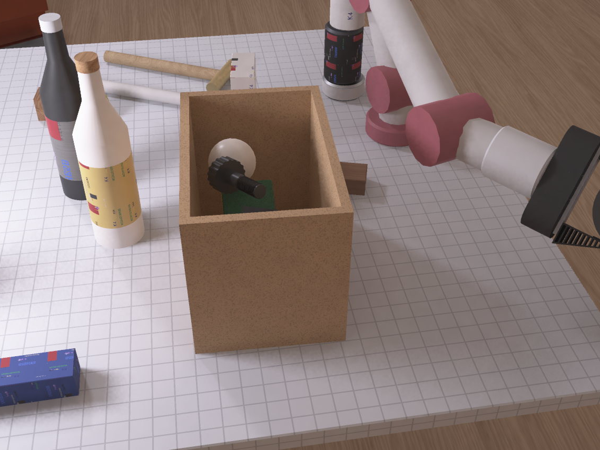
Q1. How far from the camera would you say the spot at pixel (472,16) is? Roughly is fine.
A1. It's 333 cm away.

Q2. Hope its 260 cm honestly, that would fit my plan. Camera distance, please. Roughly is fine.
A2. Maybe 333 cm.

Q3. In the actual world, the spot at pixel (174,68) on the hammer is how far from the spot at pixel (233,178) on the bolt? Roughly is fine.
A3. I'd say 66 cm.

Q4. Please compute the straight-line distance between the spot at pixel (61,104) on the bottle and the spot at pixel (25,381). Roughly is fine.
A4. 43 cm

